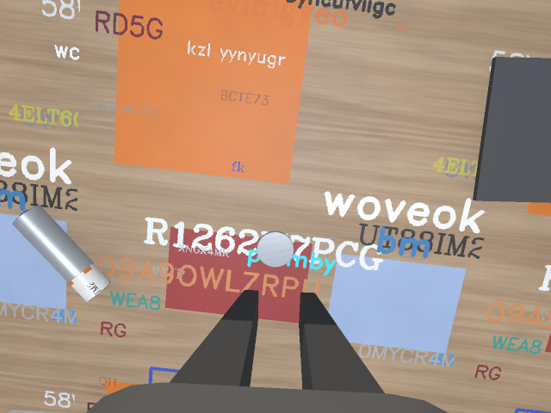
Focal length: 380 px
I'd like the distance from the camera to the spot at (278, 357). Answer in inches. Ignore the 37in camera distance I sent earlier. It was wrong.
8in

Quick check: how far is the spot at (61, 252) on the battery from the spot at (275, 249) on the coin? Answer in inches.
3.9in

